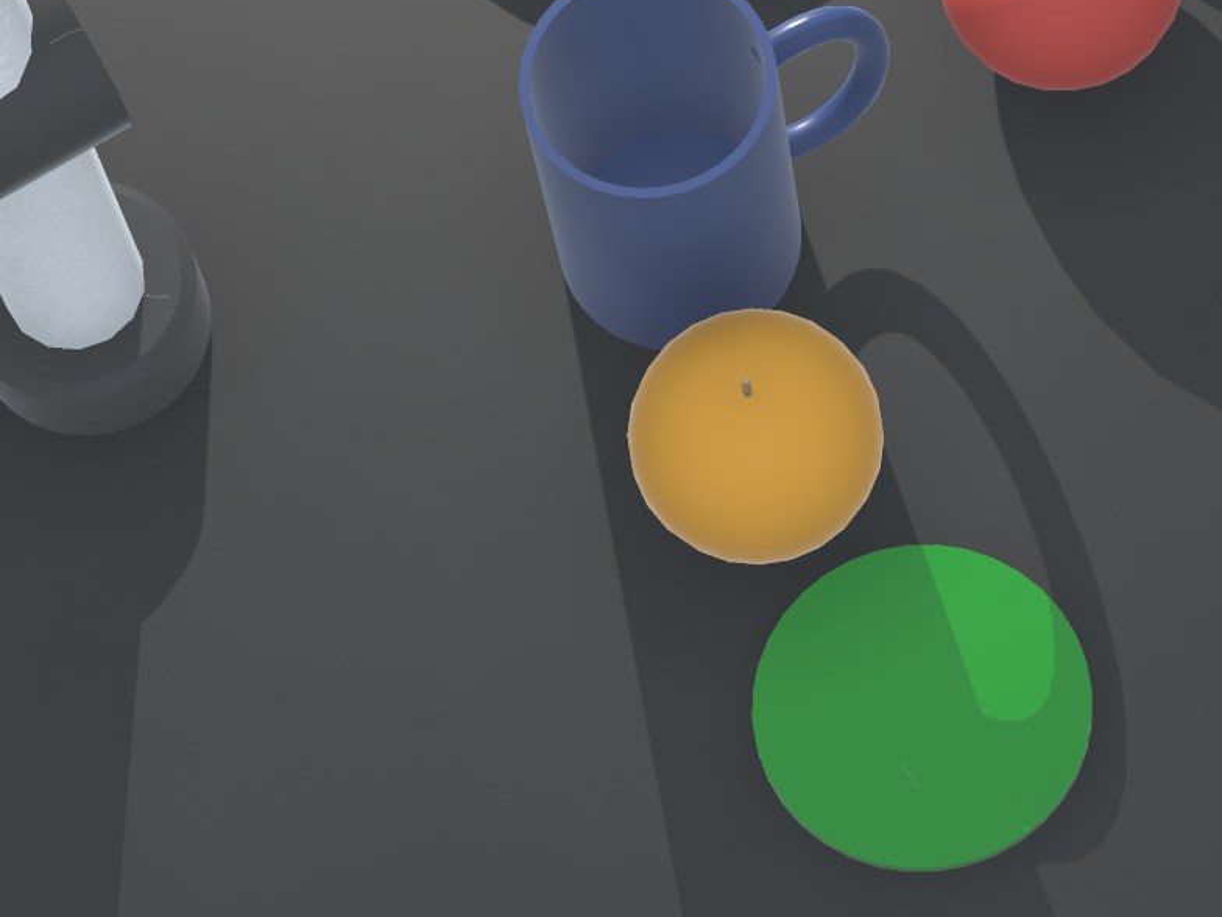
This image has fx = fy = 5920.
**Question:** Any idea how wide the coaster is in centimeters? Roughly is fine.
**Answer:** Somewhere near 10 cm.

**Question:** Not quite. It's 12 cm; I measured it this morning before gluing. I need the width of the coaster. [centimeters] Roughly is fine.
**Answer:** Using the given value, 12 cm.

